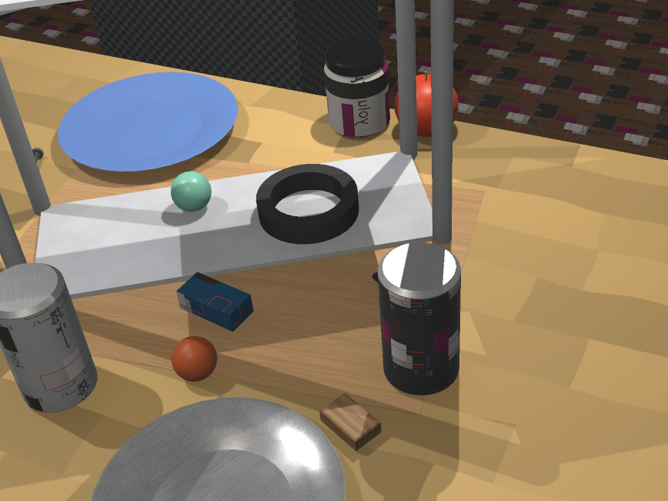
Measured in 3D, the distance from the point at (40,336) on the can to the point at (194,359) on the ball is 5 inches.
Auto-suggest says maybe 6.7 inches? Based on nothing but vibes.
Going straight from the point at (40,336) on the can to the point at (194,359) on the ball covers 5 inches.
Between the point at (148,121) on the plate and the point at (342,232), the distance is 13.1 inches.
